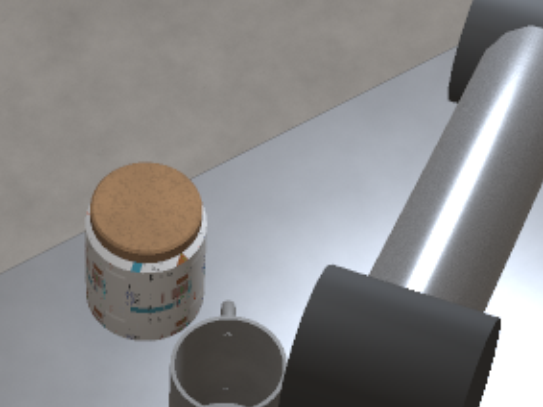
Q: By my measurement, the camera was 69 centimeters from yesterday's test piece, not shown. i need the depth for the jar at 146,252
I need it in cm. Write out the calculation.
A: Physical span ≈ 13.1 cm
Edge pixels: (145, 164), (145, 340)
Span in pixels = 340 - 164 = 176 px
Focal length ≈ 3620 px
Distance = focal length · physical span / span in pixels = 3620 · 13.1 / 176 = 269.4 cm
